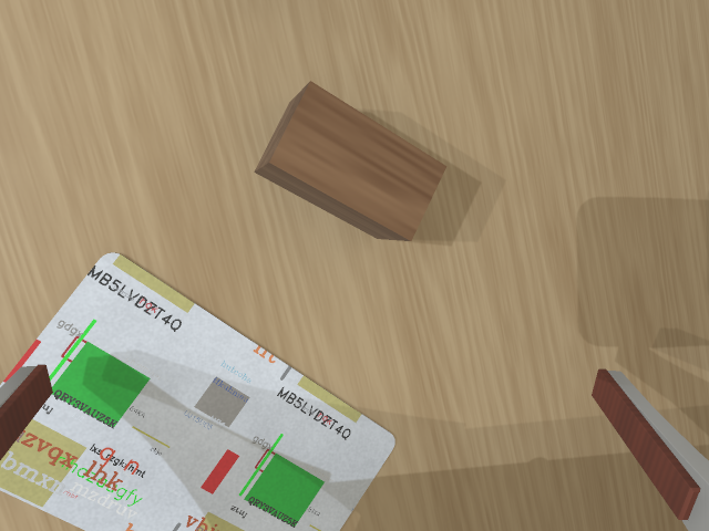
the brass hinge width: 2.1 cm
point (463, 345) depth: 14.6 cm.
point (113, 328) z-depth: 11.6 cm.
